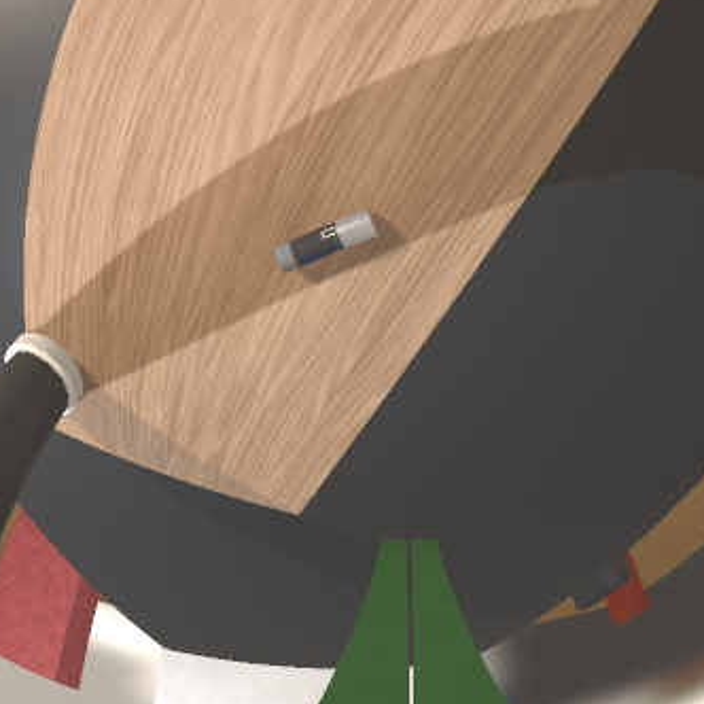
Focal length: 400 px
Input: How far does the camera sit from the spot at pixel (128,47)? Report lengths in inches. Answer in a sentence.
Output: Along the camera's viewing axis, the spot at pixel (128,47) is 6.9 inches out.
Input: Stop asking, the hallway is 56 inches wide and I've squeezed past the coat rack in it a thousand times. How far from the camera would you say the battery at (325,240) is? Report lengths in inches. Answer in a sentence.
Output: Measured from the camera, the battery at (325,240) is 9.5 inches away.
